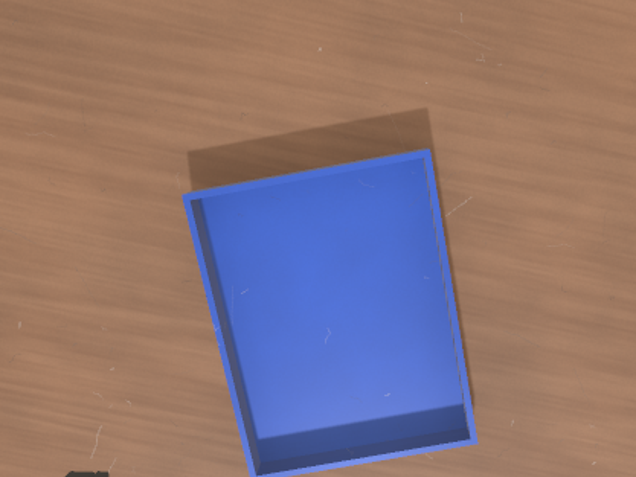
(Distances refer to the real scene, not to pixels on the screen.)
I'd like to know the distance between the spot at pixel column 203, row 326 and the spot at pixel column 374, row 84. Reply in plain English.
roughly 0.11 m

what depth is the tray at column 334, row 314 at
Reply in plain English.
Its depth is about 0.25 m.

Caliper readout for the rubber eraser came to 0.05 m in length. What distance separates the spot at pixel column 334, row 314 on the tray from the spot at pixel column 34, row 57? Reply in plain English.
0.14 m

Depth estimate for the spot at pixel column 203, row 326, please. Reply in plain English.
I'd estimate 0.26 m.

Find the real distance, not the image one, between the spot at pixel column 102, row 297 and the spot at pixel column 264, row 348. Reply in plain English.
My estimate is 0.06 m.

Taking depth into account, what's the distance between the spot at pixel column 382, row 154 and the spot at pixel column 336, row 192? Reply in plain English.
Somewhere around 0.02 m.

